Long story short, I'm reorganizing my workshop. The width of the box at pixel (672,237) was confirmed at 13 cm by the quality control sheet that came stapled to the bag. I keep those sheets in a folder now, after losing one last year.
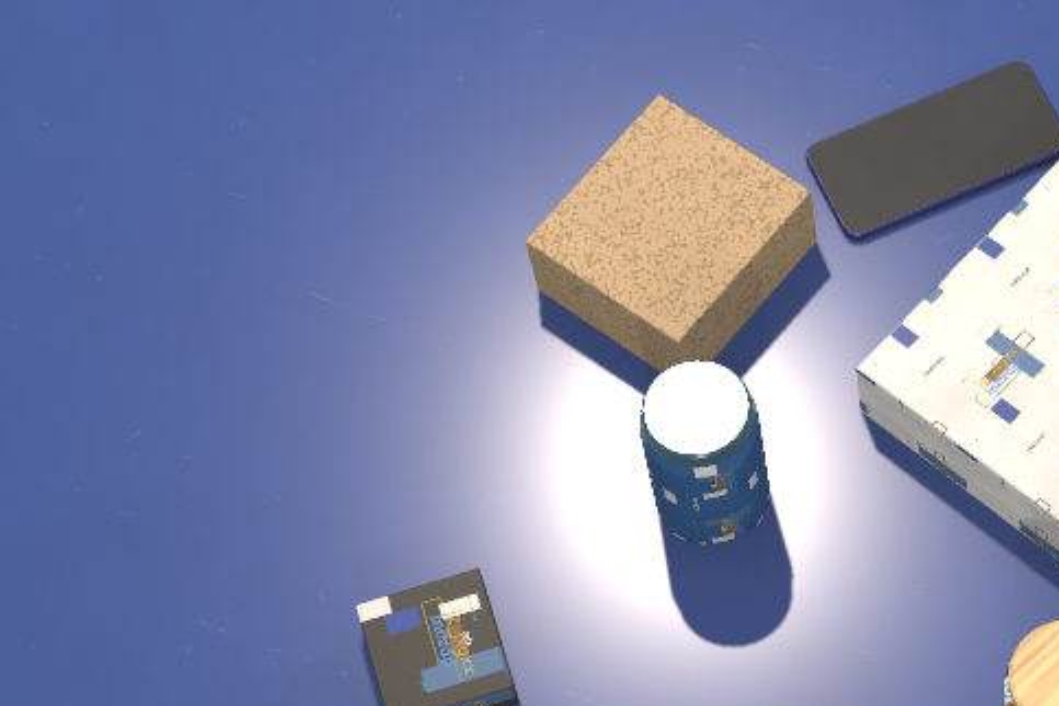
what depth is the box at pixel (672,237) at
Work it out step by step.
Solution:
Actual size ≈ 13.0 cm, as given
Edges: (592, 168), (754, 309)
Size in the image = √((754 - 592)² + (309 - 168)²) = 215 px
Focal length ≈ 3380 px
Depth = focal length · actual size / size in the image = 3380 · 13.0 / 215 = 204.4 cm
